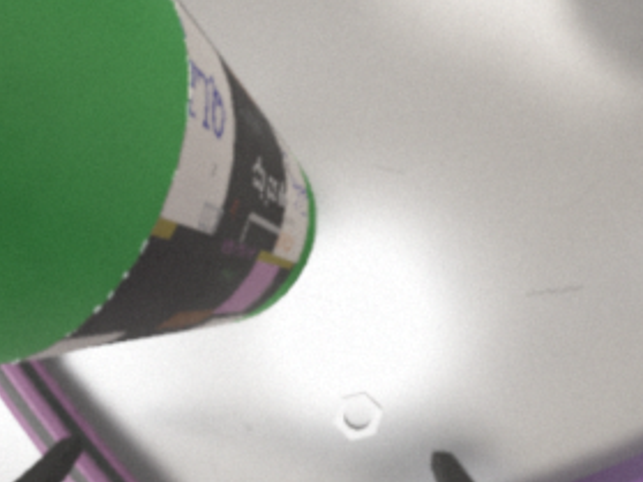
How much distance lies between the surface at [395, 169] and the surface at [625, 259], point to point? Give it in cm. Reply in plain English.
I'd say 6.1 cm.
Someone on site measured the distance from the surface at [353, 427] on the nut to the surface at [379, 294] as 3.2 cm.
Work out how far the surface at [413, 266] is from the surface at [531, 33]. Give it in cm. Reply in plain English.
6.9 cm
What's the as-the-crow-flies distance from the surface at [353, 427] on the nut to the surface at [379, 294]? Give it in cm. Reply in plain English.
I'll go with the given 3.2 cm.
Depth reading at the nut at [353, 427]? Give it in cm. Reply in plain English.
Depth: 11.9 cm.
